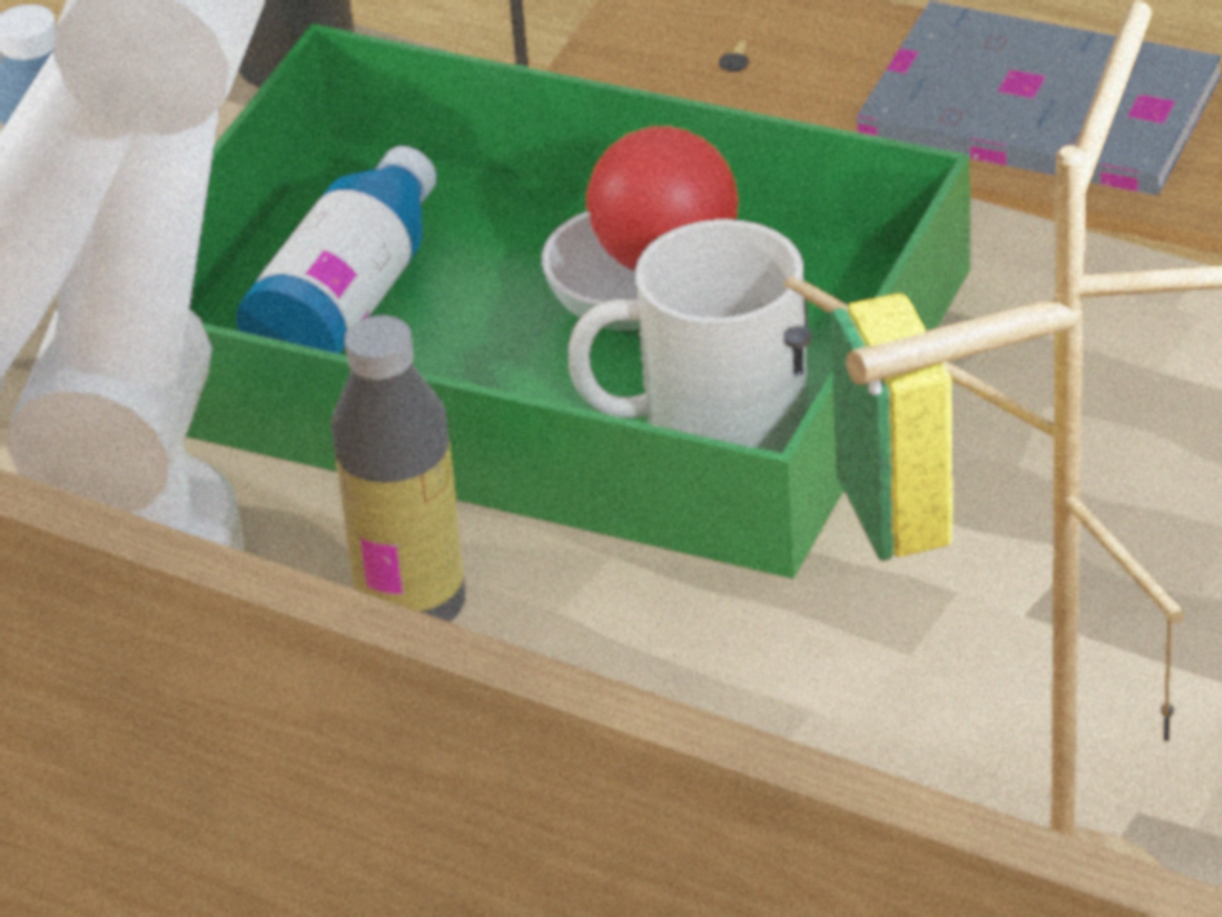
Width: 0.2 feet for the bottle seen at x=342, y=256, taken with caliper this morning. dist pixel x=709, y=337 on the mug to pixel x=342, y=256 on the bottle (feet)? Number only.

0.9

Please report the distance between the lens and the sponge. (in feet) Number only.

5.8

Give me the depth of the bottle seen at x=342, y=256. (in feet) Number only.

7.9

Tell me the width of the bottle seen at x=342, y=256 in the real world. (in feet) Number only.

0.2

